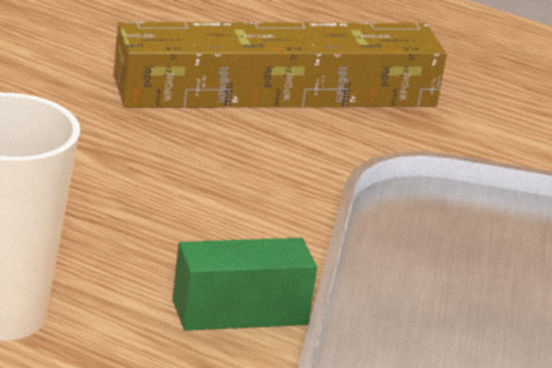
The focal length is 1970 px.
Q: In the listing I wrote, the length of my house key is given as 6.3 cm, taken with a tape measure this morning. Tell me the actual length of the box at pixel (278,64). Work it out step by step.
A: Depth ≈ 119.8 cm
Edge pixels: (114, 64), (444, 64)
Size in pixels = 444 - 114 = 330 px
Physical size = depth × size in pixels / focal length = 119.8 × 330 / 1970 = 20.1 cm
